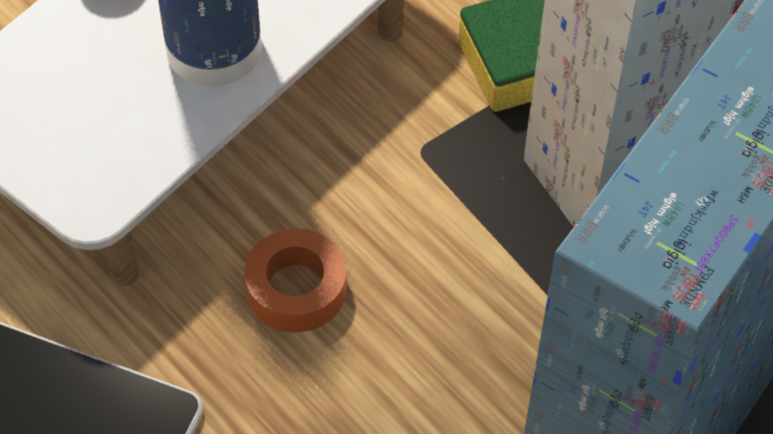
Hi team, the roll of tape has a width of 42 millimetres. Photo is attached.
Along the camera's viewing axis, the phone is 720 millimetres out.
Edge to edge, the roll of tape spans 42 millimetres.
